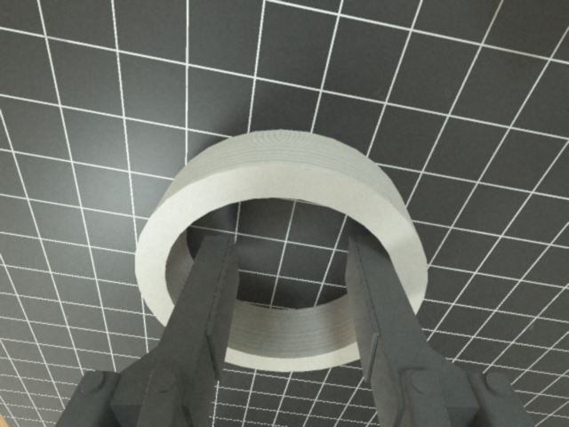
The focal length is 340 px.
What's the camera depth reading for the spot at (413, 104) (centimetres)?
~10 cm.
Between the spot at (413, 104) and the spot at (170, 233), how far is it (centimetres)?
~8.1 cm.
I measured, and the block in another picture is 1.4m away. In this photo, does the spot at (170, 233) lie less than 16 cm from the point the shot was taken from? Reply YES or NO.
YES.
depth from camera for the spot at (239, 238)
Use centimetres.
~13.2 cm.
